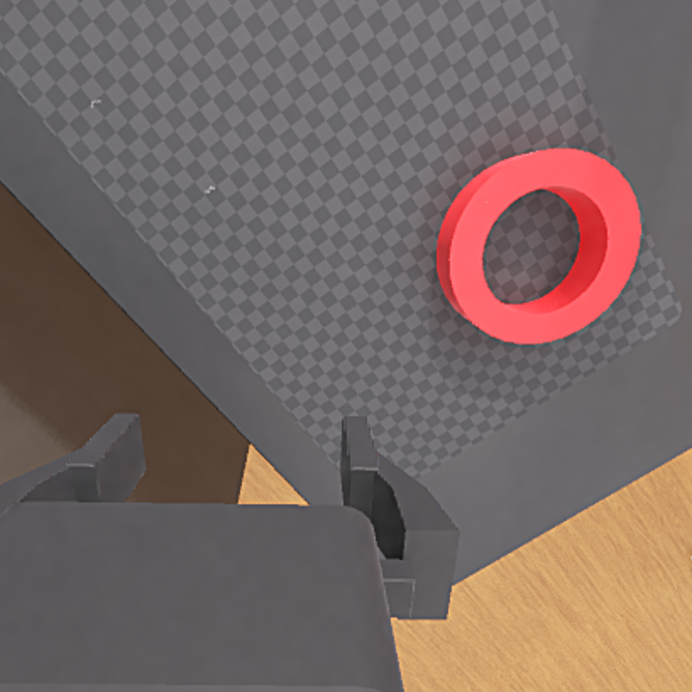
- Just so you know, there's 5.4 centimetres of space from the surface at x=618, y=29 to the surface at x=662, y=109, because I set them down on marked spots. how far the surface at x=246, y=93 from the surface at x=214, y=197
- 6 centimetres
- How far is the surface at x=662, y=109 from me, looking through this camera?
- 24.5 centimetres.
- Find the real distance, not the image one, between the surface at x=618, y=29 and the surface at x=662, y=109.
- According to the information above, 5.4 centimetres.
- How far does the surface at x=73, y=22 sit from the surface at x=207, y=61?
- Straight line: 7.2 centimetres.
